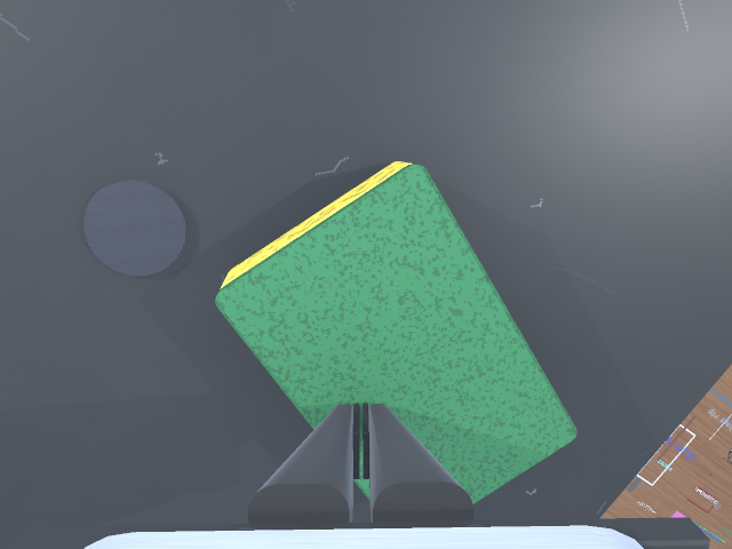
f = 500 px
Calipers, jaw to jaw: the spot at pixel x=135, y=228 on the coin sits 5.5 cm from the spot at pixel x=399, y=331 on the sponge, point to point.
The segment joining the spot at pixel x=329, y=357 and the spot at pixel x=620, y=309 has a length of 7.3 cm.
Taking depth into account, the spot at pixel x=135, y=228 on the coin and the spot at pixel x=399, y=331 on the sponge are 5.5 cm apart.
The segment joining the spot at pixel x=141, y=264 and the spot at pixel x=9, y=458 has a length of 5.3 cm.
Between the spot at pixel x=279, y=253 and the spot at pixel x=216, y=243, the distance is 2.2 cm.
